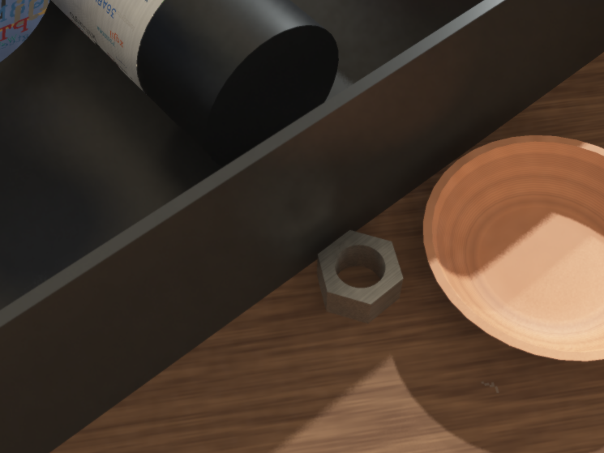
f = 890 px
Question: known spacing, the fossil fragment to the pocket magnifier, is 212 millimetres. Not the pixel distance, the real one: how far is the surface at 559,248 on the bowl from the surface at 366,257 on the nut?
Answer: 68 millimetres

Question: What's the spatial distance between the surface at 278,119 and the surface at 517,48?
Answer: 87 millimetres

